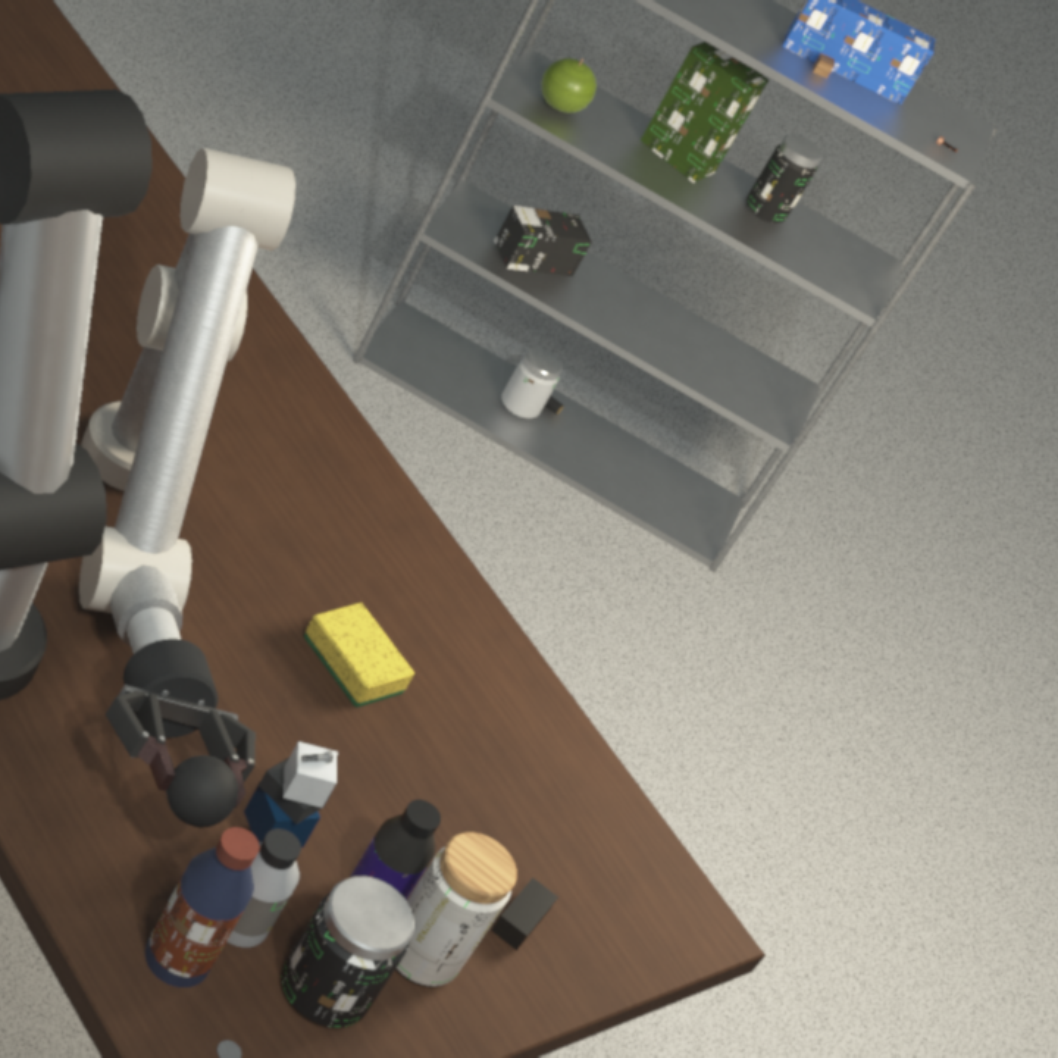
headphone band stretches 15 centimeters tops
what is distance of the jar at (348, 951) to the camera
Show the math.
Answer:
Actual size ~ 7.6 cm
Endpoints: (306, 926), (390, 977)
Apparent size = sqrt((390 - 306)**2 + (977 - 926)**2) = 98 px
Focal length ~ 2420 px
Distance = focal length * actual size / apparent size = 2420 * 7.6 / 98 = 187.7 cm
